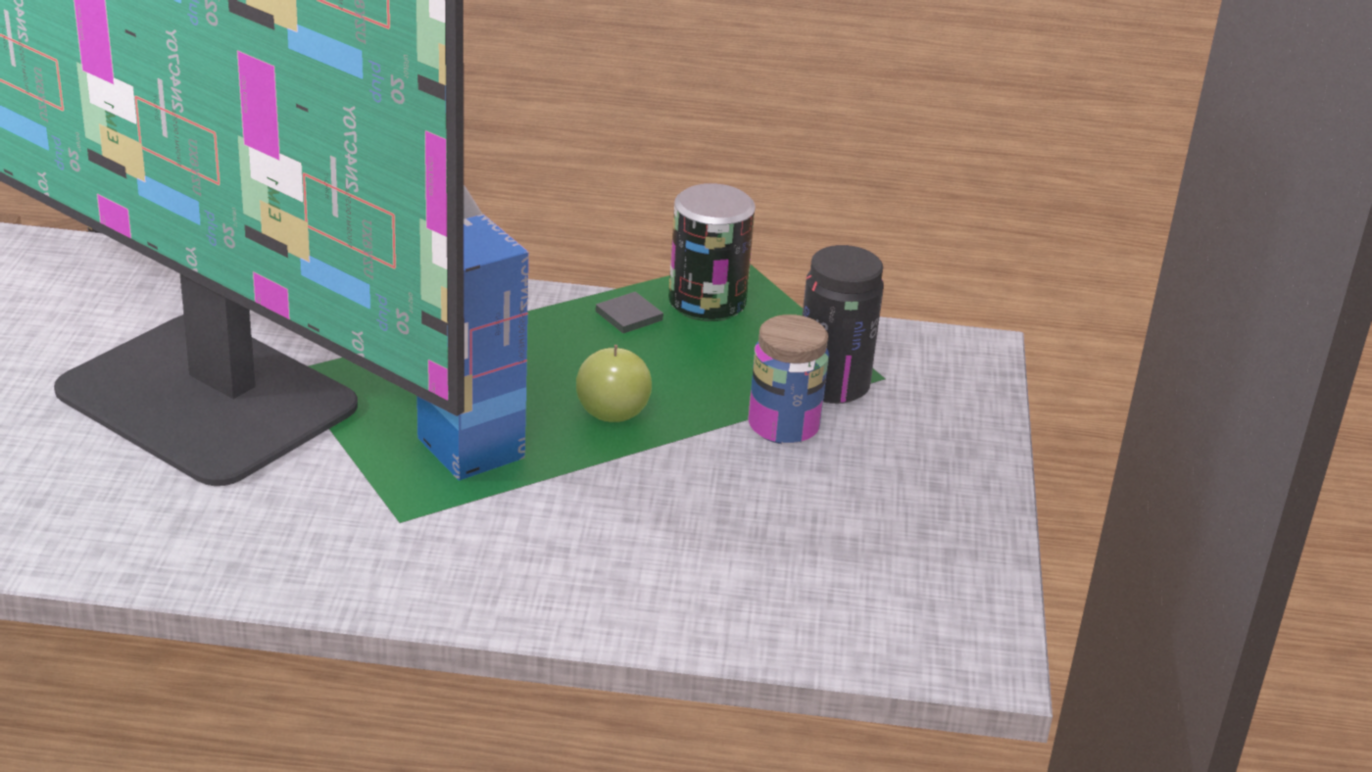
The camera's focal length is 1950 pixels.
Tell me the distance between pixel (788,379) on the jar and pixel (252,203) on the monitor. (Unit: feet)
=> 1.5
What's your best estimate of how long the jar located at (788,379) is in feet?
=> 0.4
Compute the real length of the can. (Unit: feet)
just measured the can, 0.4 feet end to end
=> 0.4
